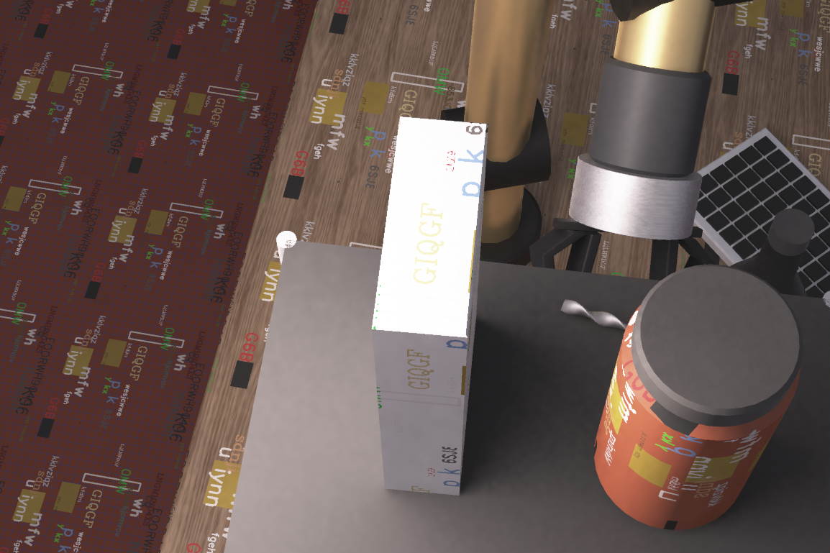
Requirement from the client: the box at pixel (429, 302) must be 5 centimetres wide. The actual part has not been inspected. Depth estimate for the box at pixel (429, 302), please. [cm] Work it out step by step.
Real size ≈ 3.8 cm
Endpoints: (376, 300), (476, 309)
Size in the image = √((476 - 376)² + (309 - 300)²) = 100 px
Focal length ≈ 1410 px
Depth = focal length · real size / size in the image = 1410 · 3.8 / 100 = 53.6 cm
